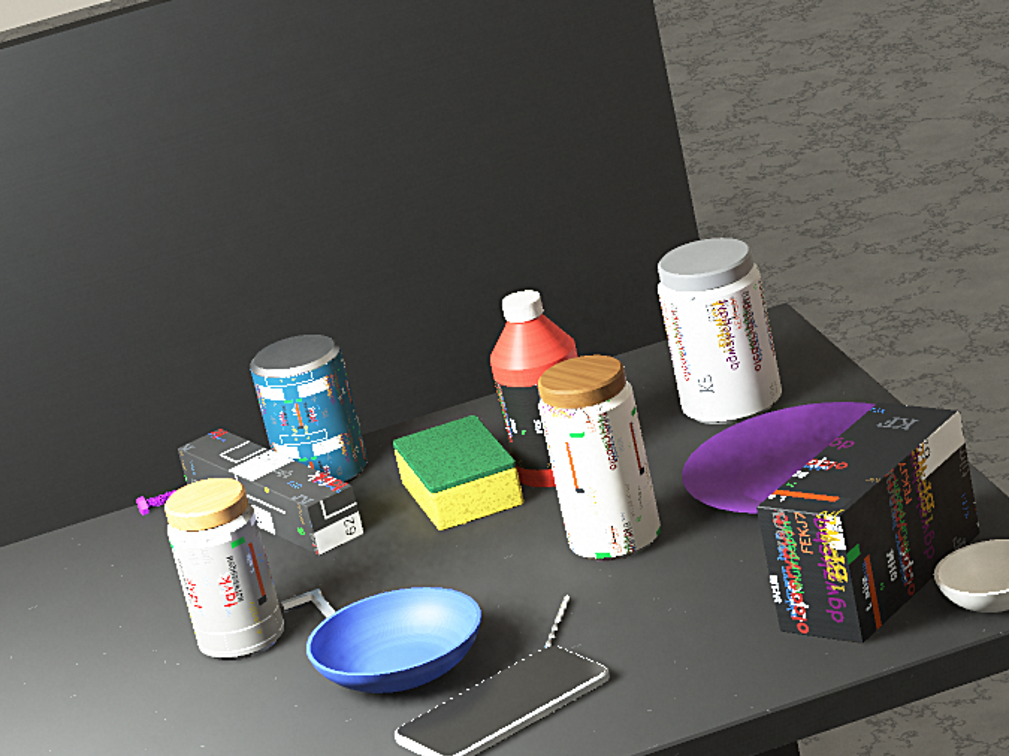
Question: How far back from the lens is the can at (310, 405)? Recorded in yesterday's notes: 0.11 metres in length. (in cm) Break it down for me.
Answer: Physical size = 11.0 cm (as stated)
Edges: (290, 337), (323, 472)
Size in the image = √((323 - 290)² + (472 - 337)²) = 139 px
Focal length ≈ 3610 px
Depth = focal length · physical size / size in the image = 3610 · 11.0 / 139 = 285.7 cm
